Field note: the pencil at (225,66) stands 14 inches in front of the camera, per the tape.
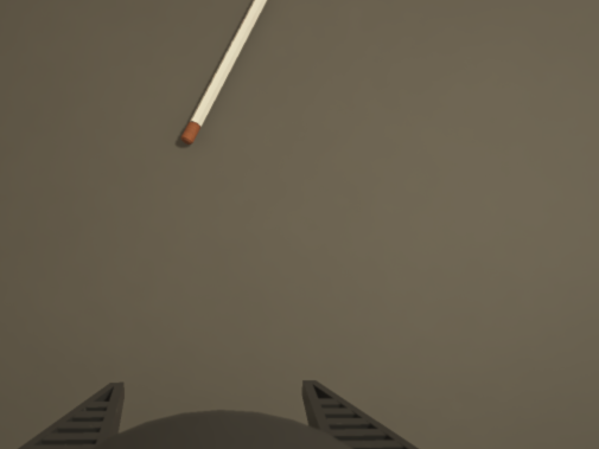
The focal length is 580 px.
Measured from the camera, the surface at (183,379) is 12.1 inches away.
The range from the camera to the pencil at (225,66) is 14 inches.
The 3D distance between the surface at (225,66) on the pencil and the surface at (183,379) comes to 7.4 inches.
